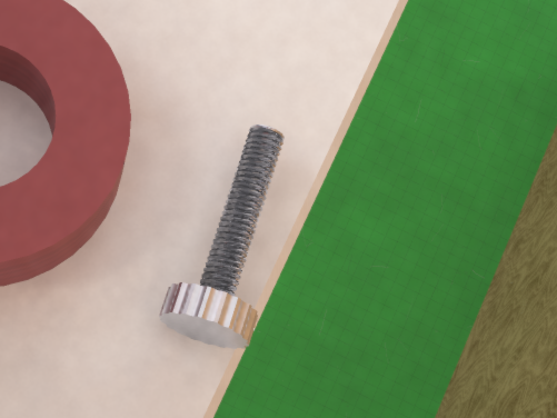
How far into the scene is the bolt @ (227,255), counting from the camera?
309 millimeters

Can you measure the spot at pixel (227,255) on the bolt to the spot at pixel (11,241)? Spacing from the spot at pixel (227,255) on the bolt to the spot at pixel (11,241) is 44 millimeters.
44 millimeters

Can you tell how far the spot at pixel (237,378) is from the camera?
960 millimeters

